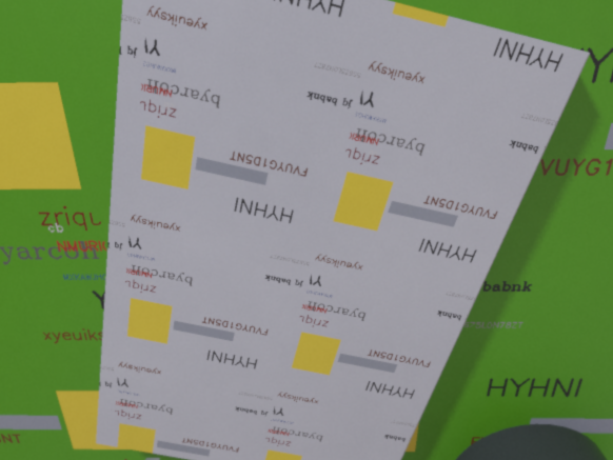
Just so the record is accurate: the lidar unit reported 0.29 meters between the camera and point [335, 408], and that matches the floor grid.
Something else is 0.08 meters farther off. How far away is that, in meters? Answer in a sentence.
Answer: That comes to 0.37 meters.
